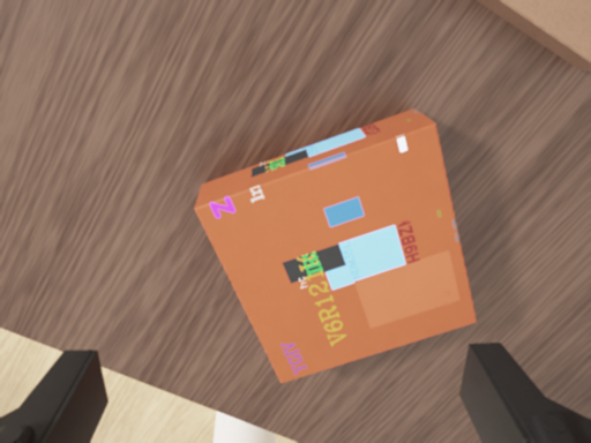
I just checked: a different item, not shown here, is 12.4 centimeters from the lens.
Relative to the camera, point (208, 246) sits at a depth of 27.1 centimeters.
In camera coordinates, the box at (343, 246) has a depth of 23.8 centimeters.
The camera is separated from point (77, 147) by 24 centimeters.
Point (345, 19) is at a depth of 22.2 centimeters.
